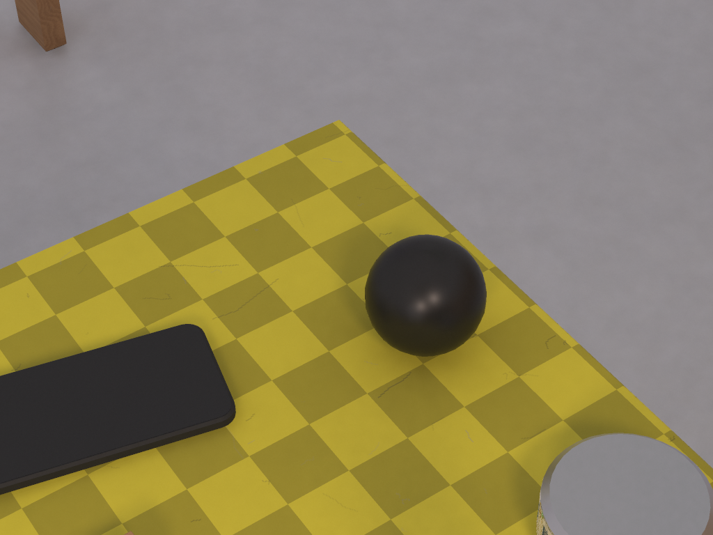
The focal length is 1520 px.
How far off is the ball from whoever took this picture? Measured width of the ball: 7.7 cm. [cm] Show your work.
Real size = 7.7 cm (given)
Edge pixels: (365, 295), (486, 295)
Size in the image = 486 - 365 = 121 px
Distance from the camera = focal length × real size / size in the image = 1520 × 7.7 / 121 = 96.7 cm
